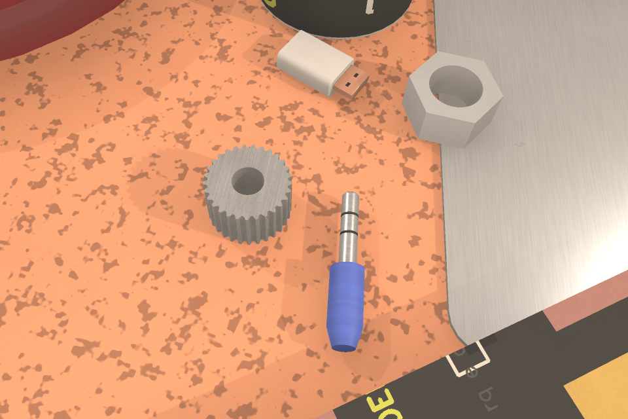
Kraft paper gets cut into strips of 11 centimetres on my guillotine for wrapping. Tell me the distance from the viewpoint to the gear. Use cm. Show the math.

Actual size ≈ 3.0 cm
Edges: (205, 194), (291, 194)
Size in the image = 291 - 205 = 86 px
Focal length ≈ 620 px
Depth = focal length · actual size / size in the image = 620 · 3.0 / 86 = 21.6 cm
